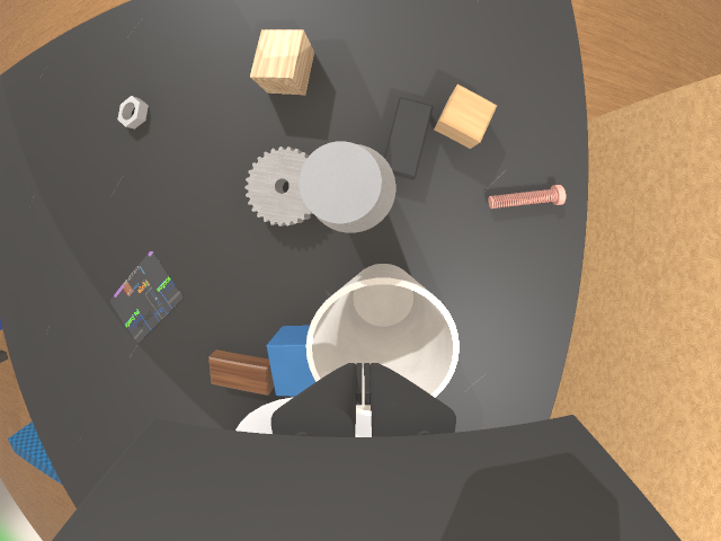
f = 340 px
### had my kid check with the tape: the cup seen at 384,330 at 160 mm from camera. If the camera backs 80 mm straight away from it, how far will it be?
240 mm

